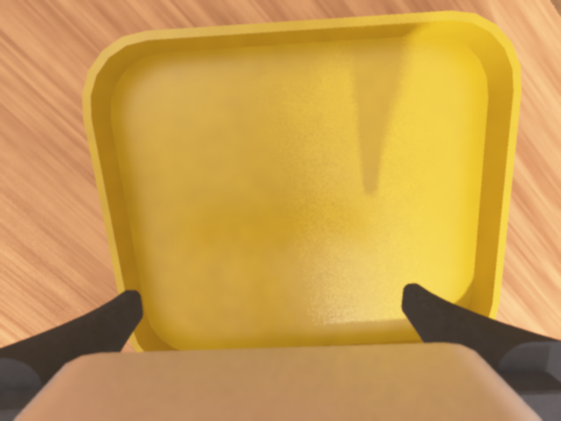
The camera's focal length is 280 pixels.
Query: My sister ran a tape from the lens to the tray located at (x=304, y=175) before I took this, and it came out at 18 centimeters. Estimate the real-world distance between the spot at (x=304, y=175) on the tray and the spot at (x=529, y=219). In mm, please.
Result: 158 mm.
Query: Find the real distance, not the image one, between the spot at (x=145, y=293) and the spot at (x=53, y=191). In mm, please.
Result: 90 mm.
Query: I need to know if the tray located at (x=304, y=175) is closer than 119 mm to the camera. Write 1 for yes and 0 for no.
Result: 0
